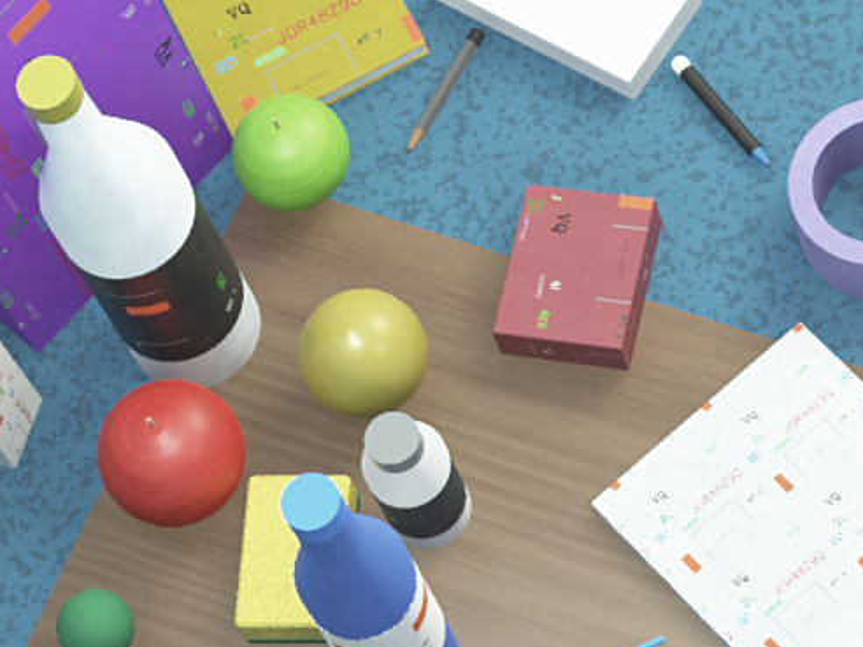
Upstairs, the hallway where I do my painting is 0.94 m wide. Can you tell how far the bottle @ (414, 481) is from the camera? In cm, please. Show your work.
Physical size ≈ 4.5 cm
Opposite edges: (376, 497), (452, 460)
Size in pixels = √((452 - 376)² + (497 - 460)²) = 85 px
Focal length ≈ 3880 px
Distance = focal length · physical size / size in pixels = 3880 · 4.5 / 85 = 205.4 cm
